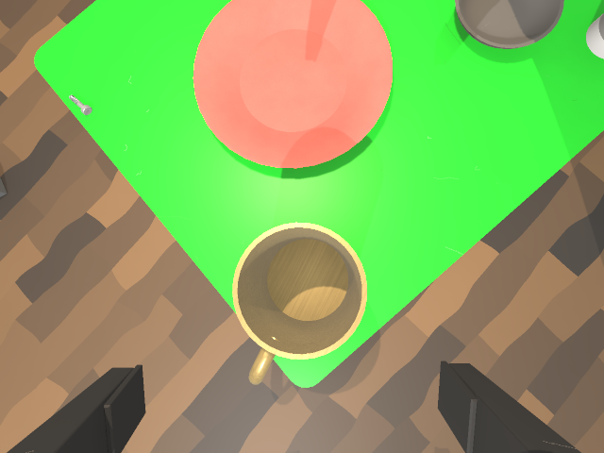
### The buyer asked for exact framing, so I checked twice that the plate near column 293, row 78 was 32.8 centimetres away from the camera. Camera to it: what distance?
It's 32.8 centimetres away.

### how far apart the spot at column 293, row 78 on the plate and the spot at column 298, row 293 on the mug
It comes to 20.3 centimetres.

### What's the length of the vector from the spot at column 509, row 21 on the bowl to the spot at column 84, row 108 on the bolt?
41.2 centimetres

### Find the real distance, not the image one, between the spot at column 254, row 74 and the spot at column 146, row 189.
I get 15.2 centimetres.

